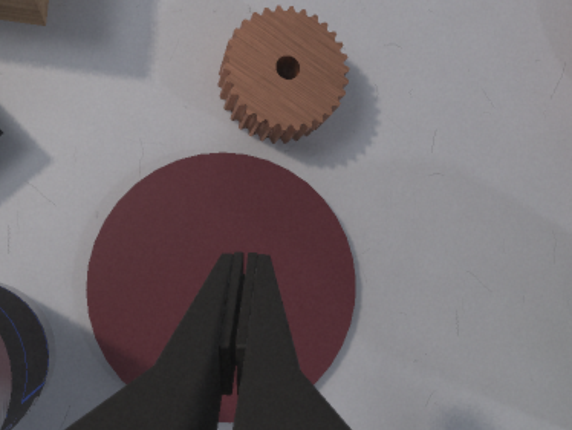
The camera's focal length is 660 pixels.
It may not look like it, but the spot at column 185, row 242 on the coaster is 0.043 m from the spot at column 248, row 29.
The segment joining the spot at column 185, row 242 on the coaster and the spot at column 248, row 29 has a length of 0.043 m.
